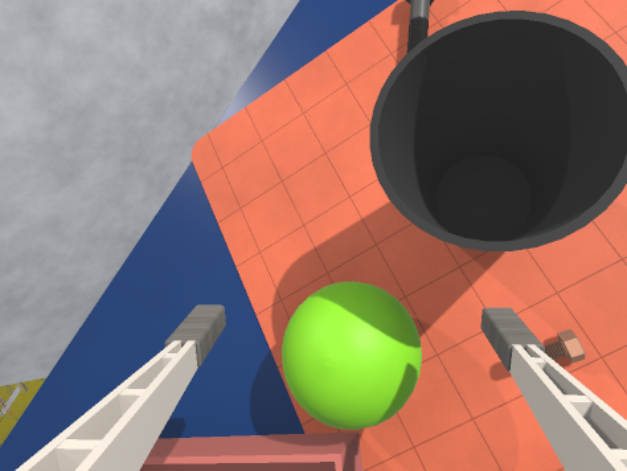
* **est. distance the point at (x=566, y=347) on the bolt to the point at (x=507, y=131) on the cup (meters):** 0.104
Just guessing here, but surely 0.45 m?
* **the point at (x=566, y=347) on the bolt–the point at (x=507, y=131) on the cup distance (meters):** 0.104
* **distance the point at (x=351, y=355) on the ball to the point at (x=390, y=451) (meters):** 0.087
